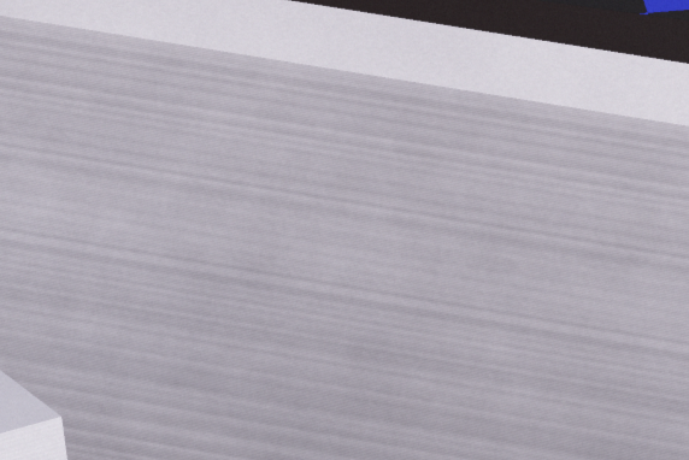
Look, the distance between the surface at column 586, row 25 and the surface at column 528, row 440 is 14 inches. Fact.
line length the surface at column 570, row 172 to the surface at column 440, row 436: 3 inches.
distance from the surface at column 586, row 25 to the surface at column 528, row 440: 14 inches.
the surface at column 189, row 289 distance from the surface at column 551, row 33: 14 inches.
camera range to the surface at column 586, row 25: 57 inches.
